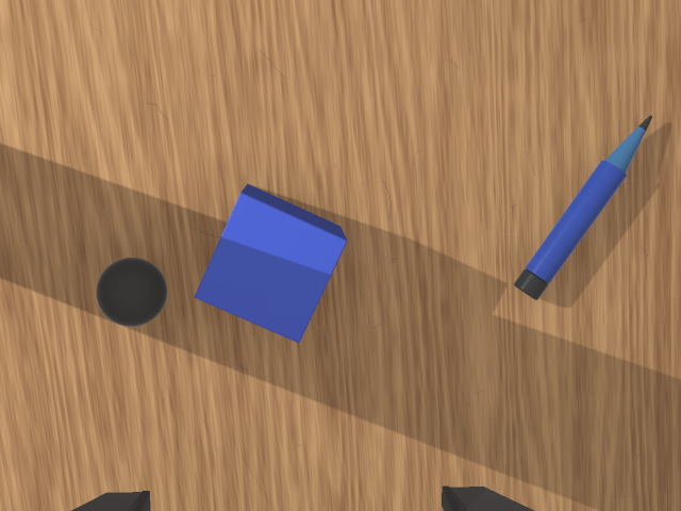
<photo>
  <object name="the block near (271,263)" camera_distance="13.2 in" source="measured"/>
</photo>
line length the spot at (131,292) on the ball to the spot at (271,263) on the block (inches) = 2.8
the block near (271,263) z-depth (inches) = 13.2
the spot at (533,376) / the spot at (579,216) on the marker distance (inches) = 3.6
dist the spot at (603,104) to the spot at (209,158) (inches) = 8
